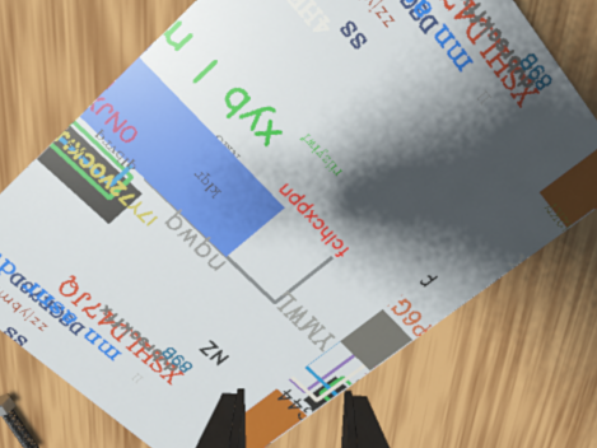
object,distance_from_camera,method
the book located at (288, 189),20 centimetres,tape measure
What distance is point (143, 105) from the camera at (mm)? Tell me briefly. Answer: 189 mm from the camera.
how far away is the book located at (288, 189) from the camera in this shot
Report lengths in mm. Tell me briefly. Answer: Using the given value, 200 mm.
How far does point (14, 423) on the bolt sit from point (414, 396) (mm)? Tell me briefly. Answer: 148 mm
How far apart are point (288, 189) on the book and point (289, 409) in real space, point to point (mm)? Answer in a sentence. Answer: I get 79 mm.
